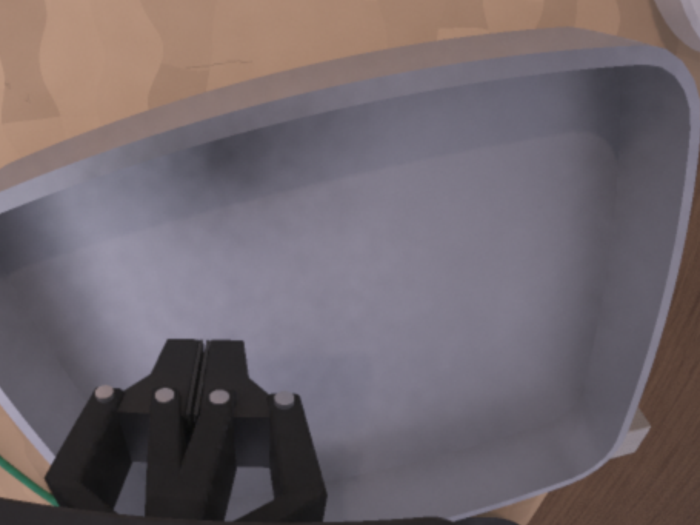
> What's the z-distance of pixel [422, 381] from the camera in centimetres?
approx. 23.6 cm
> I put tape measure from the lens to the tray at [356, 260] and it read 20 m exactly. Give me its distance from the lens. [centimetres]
I think there's been a mix-up: it looks like 19.5 cm, not 20 m.
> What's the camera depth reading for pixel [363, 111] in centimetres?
approx. 16.5 cm
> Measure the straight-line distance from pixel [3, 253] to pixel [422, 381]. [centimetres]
approx. 20 cm
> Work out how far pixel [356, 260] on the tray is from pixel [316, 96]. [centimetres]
approx. 8.7 cm
